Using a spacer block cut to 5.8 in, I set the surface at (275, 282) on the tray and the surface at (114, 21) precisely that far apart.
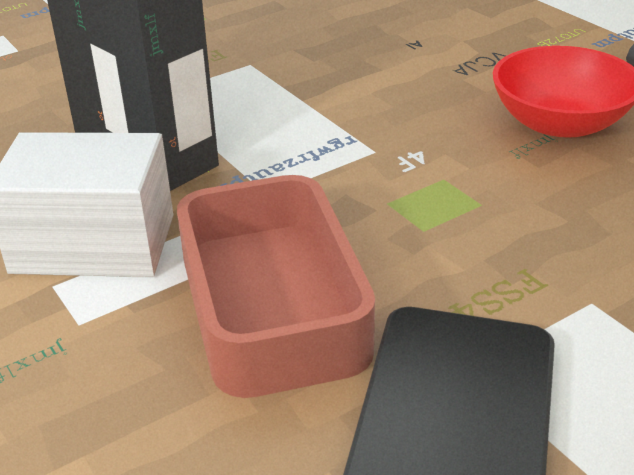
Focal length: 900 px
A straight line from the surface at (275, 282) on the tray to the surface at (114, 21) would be 5.8 in long.
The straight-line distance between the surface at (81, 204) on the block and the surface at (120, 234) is 0.9 in.
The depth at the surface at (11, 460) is 13.1 in.
